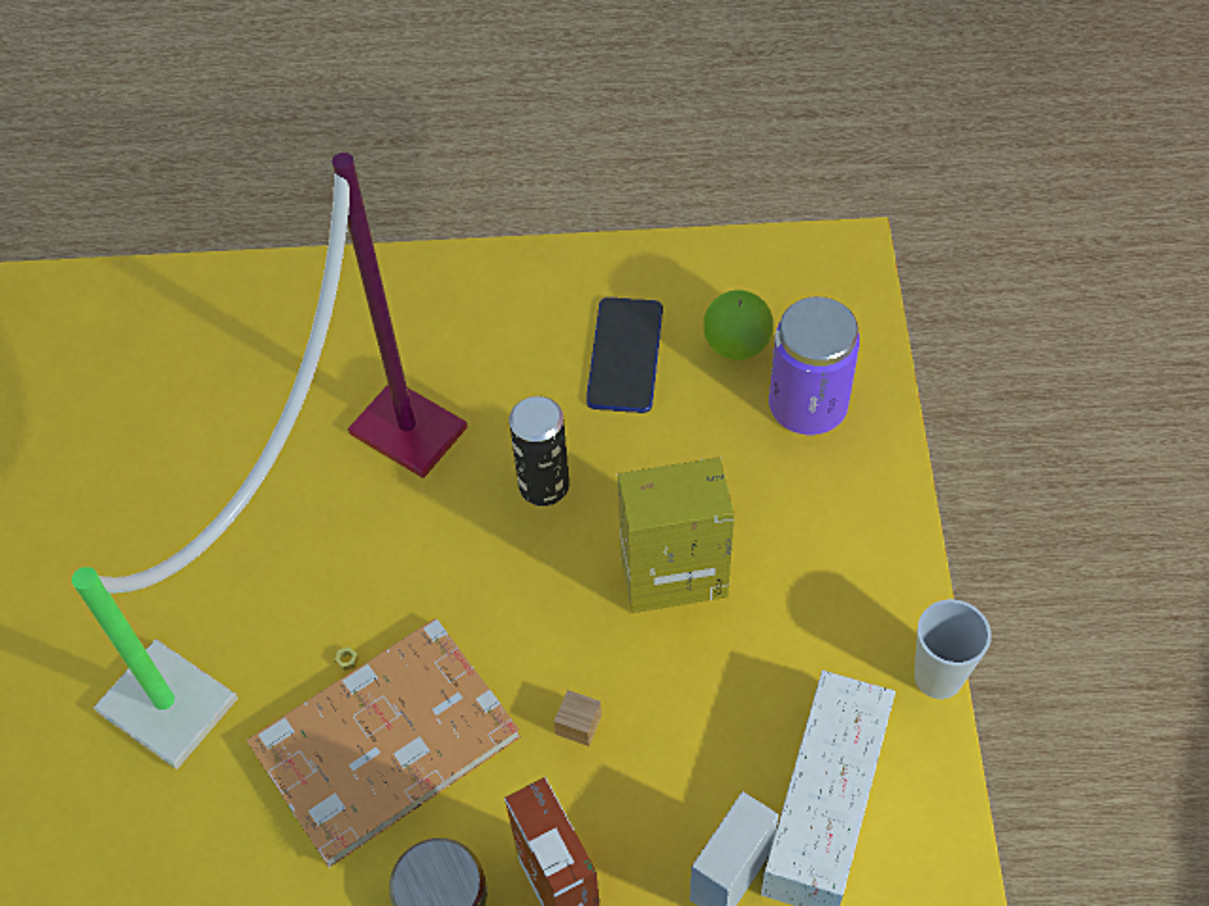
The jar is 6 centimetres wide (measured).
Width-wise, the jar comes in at 6 centimetres.
